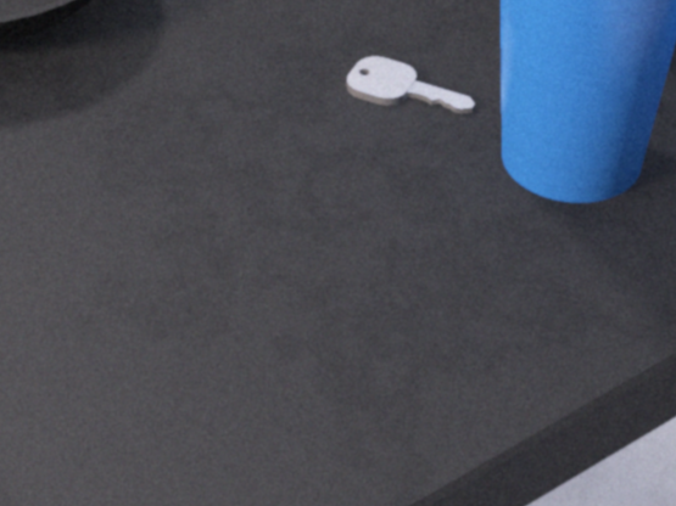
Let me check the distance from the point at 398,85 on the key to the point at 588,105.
Looks like 92 mm.
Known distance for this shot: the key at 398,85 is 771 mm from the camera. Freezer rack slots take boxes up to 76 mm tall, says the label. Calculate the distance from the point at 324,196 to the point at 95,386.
I get 112 mm.
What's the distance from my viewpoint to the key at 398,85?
The depth is 771 mm.
